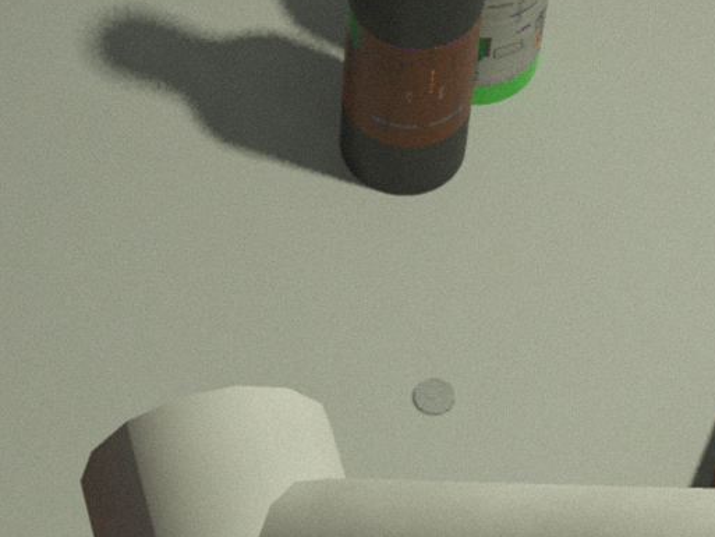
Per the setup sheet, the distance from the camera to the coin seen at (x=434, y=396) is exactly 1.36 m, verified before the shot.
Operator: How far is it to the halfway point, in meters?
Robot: 0.68 m
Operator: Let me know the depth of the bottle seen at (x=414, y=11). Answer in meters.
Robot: approximately 1.3 m
